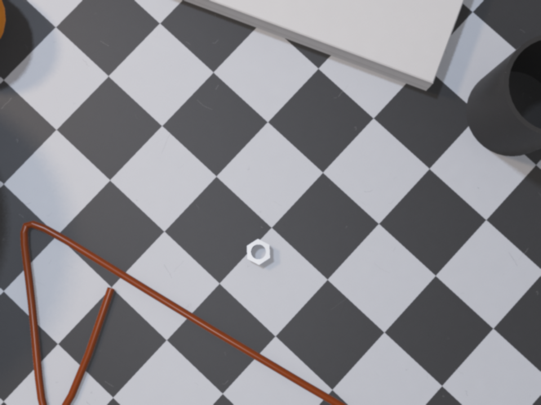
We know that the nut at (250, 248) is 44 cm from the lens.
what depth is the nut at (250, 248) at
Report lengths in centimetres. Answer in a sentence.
In camera coordinates, the nut at (250, 248) has a depth of 44 cm.

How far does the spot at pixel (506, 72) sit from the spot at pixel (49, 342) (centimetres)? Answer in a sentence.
As the crow flies, the spot at pixel (49, 342) to the spot at pixel (506, 72) is 36.2 cm.

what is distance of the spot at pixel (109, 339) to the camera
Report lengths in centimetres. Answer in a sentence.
Seen from the camera, the spot at pixel (109, 339) lies at a depth of 44.4 cm.

